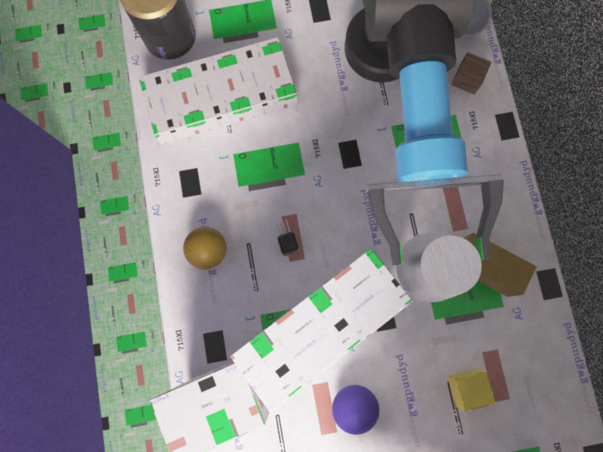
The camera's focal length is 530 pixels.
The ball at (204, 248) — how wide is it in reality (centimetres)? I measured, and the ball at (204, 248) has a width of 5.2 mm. About 5.2cm, going by the photo. Is 5.2 mm a typo?
